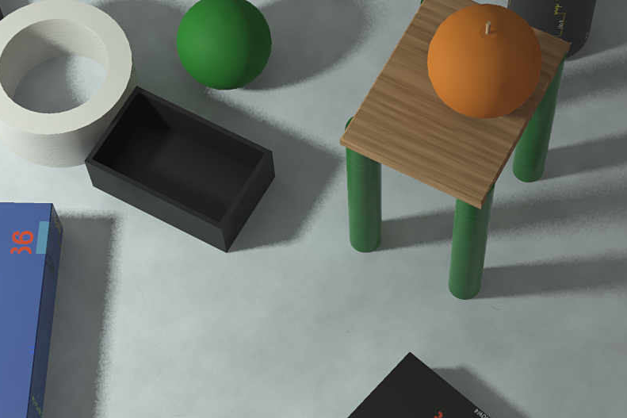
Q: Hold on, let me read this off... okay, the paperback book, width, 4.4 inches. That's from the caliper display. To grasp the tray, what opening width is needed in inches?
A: 2.9
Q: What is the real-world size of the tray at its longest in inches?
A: 4.5
